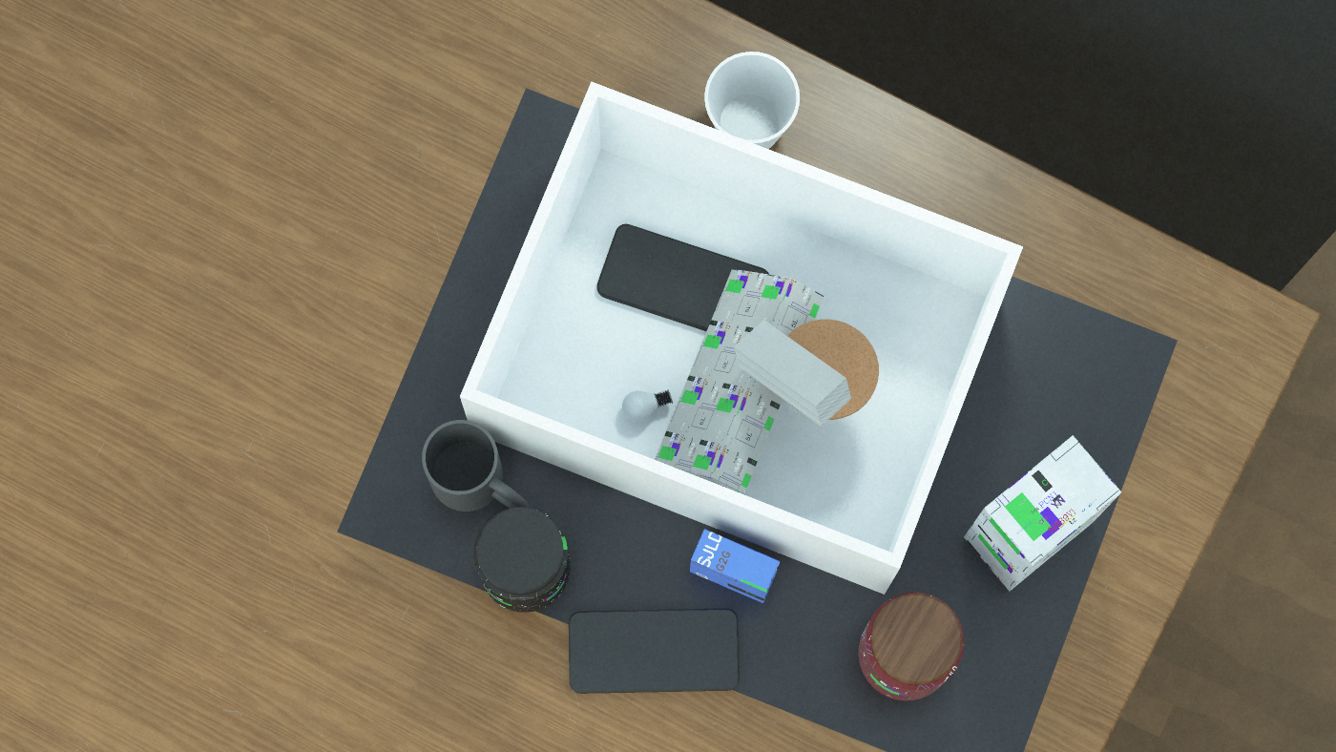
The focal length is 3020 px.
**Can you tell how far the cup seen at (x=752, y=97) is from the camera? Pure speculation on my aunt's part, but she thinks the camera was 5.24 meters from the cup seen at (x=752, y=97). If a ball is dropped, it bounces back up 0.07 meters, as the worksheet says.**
2.8 meters.

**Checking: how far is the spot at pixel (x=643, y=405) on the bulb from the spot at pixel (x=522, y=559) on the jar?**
0.2 meters.

